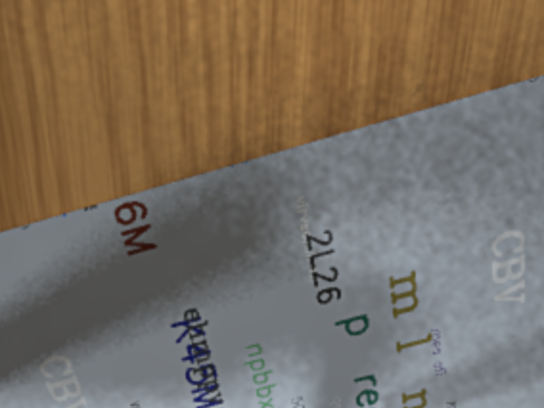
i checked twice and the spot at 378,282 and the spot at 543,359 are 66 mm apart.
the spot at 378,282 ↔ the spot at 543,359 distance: 66 mm
